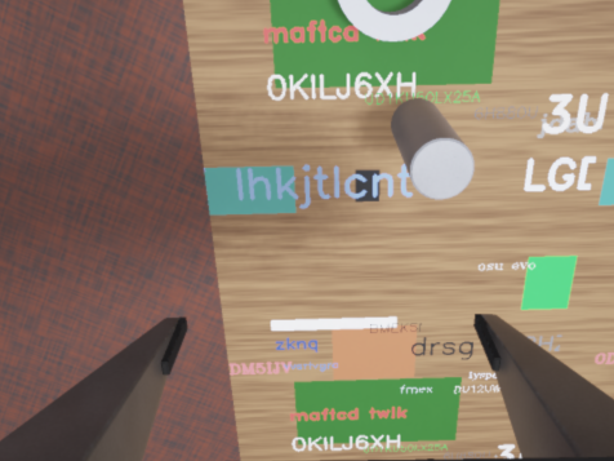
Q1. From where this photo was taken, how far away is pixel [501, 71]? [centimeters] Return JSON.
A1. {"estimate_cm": 29}

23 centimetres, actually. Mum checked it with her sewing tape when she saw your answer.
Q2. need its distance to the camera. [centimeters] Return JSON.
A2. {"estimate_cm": 23}

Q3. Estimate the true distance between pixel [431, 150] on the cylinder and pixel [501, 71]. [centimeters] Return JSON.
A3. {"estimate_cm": 7}

